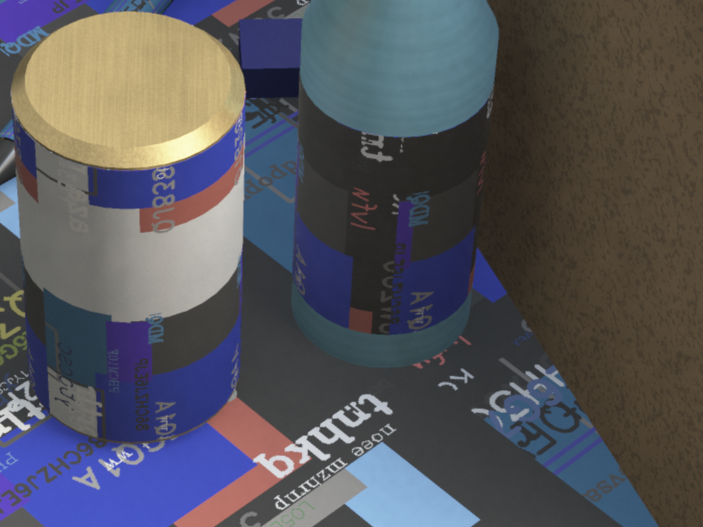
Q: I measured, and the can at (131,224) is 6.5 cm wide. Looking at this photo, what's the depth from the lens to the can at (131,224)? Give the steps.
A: Actual span = 6.5 cm (as stated)
Edges: (19, 227), (242, 227)
Apparent span = 242 − 19 = 223 px
Focal length ≈ 2760 px
Depth = focal length × actual span ÷ apparent span = 2760 × 6.5 ÷ 223 = 80.4 cm
